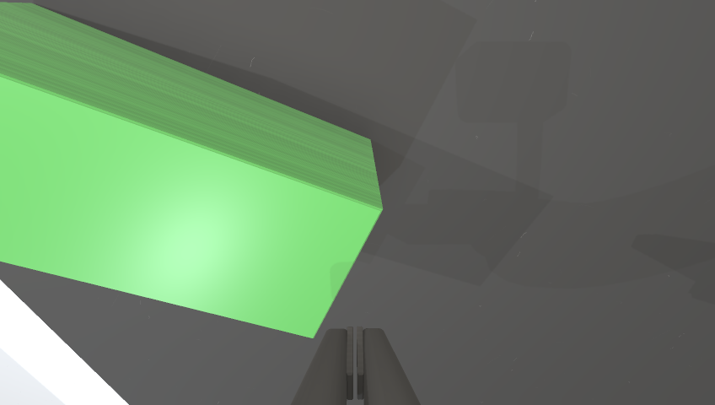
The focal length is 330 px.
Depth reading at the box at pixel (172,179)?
5.2 inches

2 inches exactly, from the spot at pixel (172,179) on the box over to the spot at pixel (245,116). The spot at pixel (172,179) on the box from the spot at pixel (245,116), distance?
2 inches

